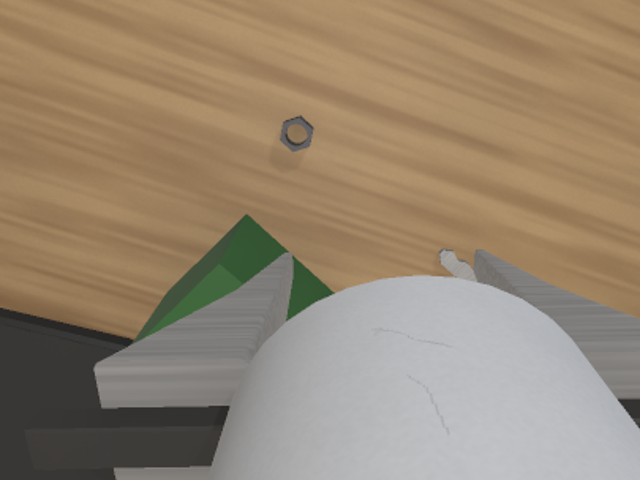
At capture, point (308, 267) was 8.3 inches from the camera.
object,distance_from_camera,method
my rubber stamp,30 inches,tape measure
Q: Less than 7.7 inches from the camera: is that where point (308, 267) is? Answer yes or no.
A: no
